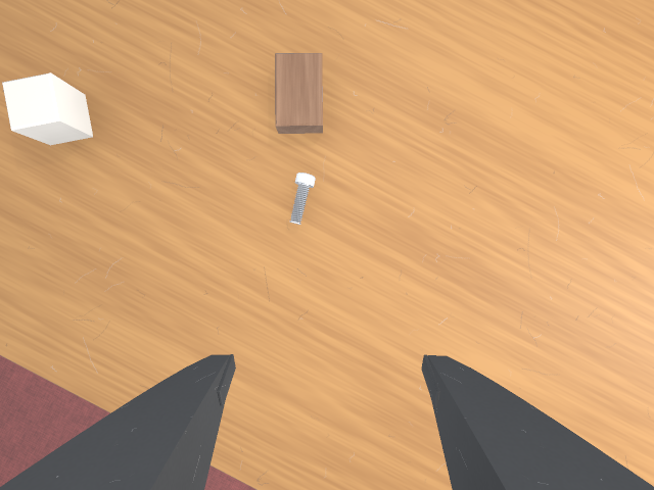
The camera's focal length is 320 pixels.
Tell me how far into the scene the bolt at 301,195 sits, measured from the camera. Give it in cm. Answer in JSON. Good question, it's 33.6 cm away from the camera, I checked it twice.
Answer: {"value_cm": 33.6}
